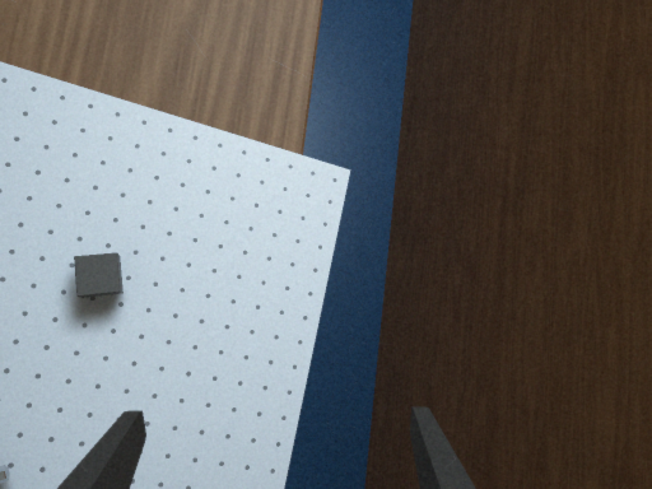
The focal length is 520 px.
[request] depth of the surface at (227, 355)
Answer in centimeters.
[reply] 30.4
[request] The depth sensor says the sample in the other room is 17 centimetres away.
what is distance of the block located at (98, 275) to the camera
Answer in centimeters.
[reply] 27
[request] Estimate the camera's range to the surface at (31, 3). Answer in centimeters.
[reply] 29.7
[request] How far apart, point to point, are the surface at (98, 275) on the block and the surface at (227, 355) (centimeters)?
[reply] 8.4
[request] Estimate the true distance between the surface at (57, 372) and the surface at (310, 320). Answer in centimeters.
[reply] 14.1
